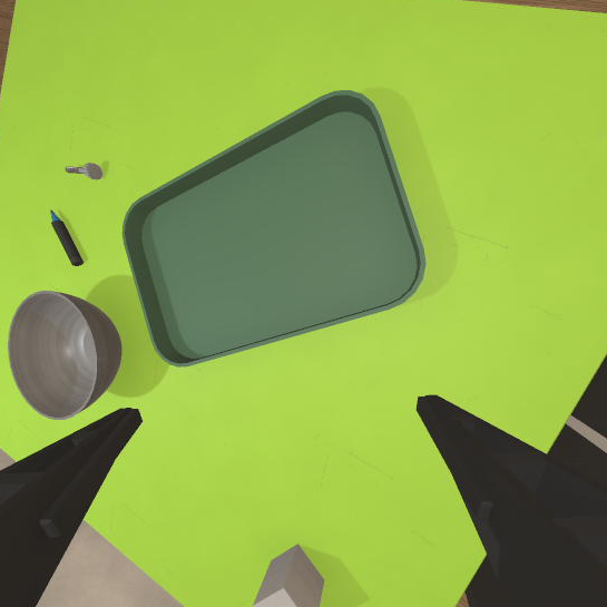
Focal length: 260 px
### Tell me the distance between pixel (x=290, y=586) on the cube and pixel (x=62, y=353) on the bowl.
0.395 meters.

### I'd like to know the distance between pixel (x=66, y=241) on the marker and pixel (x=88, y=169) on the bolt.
0.102 meters.

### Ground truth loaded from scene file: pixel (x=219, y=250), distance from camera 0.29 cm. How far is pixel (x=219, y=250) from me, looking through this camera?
I think there's been a mix-up: it looks like 0.294 meters, not 0.29 cm.

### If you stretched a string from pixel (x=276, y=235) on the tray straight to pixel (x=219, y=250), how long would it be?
0.071 meters.

